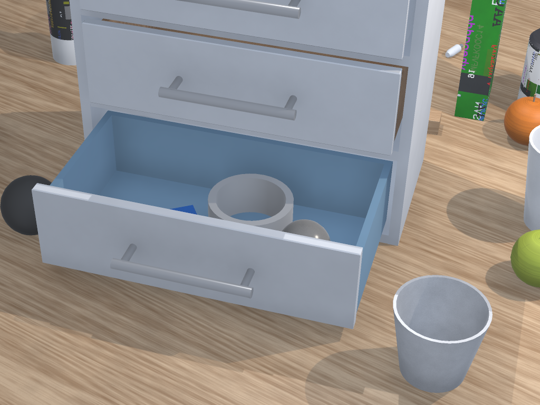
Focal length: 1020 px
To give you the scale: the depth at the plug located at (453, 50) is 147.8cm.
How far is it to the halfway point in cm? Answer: 73.9cm
